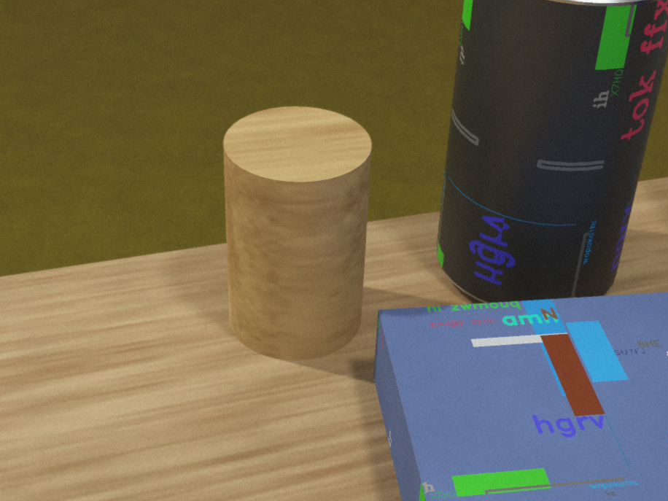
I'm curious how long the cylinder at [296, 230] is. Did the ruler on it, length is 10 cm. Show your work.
Real span = 10.0 cm (given)
So the length is 10.0 cm.
